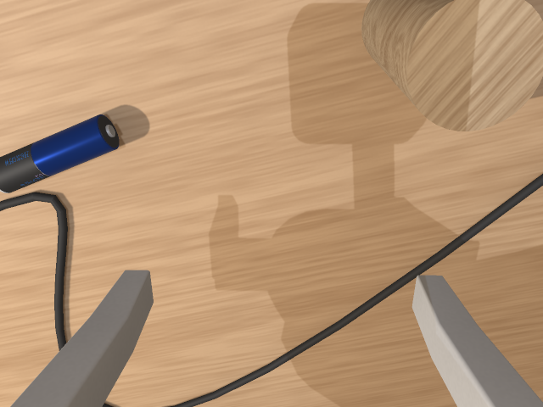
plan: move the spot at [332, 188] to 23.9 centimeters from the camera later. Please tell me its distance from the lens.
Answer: About 20.4 centimeters.
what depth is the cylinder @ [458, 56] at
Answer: It's 11.2 centimeters away.
